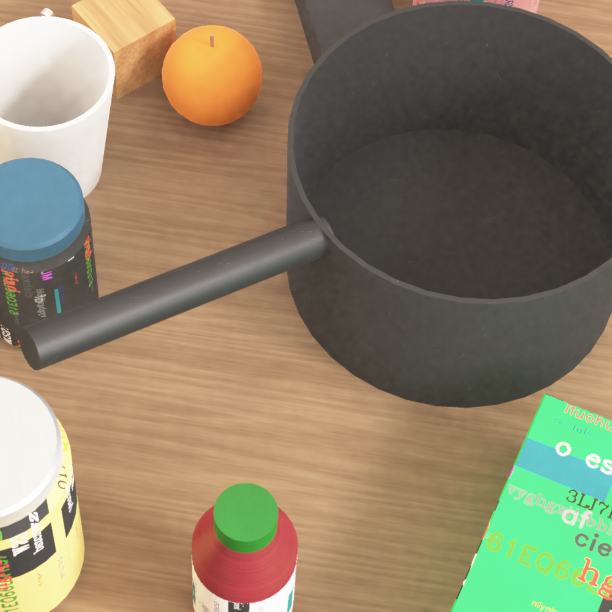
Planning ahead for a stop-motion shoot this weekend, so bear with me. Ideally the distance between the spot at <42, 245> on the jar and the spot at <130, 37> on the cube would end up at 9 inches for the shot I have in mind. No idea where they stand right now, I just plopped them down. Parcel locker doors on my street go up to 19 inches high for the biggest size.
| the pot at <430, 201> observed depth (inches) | 42.9 |
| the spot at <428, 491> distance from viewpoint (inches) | 39.1 |
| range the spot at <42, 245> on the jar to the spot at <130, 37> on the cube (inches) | 7.9 |
